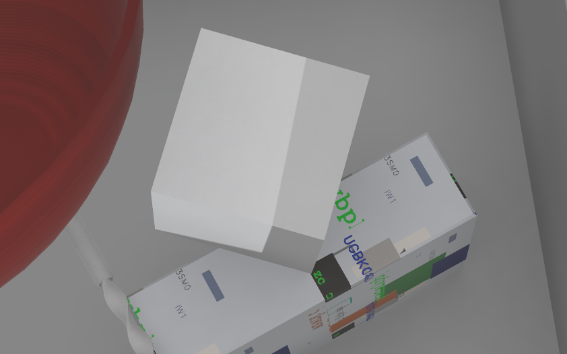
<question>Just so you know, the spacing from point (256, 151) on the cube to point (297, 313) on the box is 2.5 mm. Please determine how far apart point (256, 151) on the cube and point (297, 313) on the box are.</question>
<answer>That 2.5 mm doesn't fit this picture. I'd estimate 55 mm.</answer>
